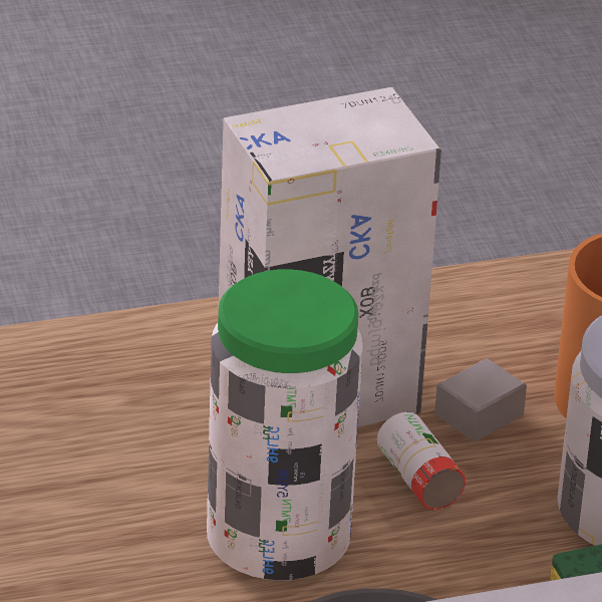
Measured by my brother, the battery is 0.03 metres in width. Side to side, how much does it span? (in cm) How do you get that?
True size = 3.0 cm, as given
No estimate is needed, so the answer is 3.0 cm.
